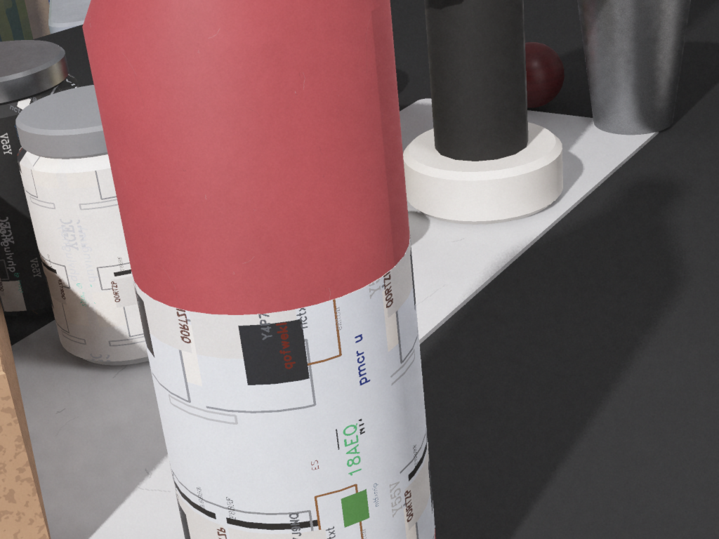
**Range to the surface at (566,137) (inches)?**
It's about 34 in away.

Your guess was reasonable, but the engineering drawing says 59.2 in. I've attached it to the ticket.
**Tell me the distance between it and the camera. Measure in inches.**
The camera is 59.2 in from the surface at (566,137).

